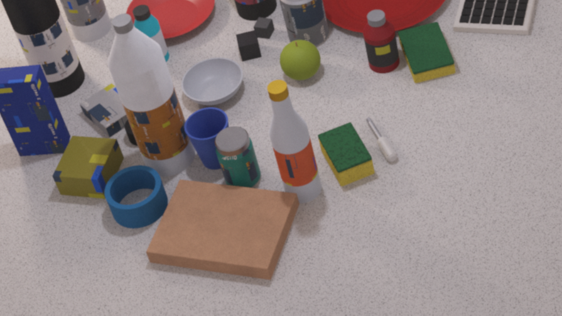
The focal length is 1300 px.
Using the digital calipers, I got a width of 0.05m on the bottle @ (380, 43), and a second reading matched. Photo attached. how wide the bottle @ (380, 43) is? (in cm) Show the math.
Actual size: about 5.0 cm, as given
No estimate is needed, so the answer is 5.0 cm.
